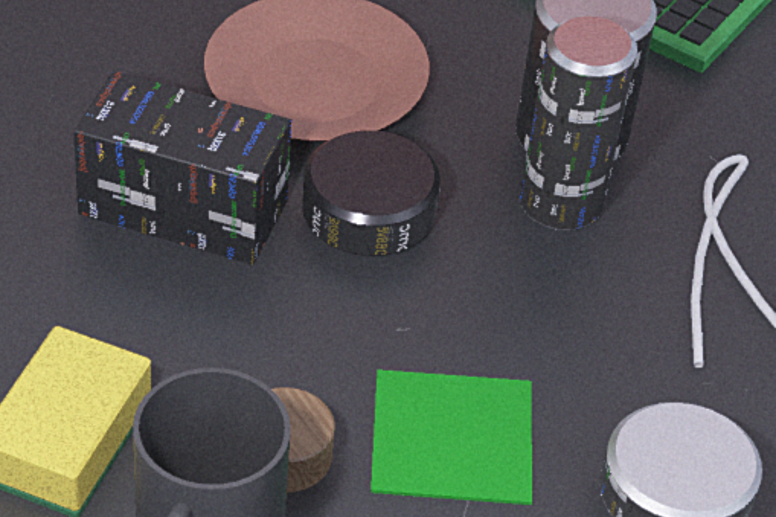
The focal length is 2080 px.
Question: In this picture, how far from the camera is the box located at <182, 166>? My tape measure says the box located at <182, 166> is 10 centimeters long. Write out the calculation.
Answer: Real span: about 10.0 cm (as stated)
Opposite edges: (73, 137), (287, 196)
Span in pixels = sqrt((287 - 73)^2 + (196 - 137)^2) = 222 px
Distance from the camera = focal length * real span / span in pixels = 2080 * 10.0 / 222 = 93.7 cm
